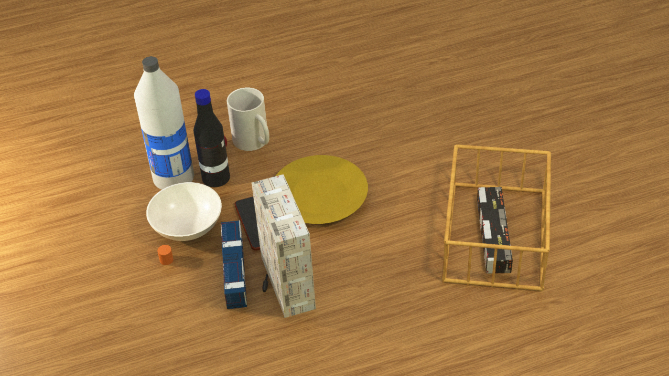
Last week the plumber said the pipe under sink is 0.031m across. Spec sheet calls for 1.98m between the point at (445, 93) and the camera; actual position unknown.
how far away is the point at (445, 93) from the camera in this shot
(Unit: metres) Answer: 2.45
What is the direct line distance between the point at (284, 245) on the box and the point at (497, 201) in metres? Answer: 0.5
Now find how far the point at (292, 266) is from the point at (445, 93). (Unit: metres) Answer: 0.72
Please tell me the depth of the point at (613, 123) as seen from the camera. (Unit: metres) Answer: 2.36
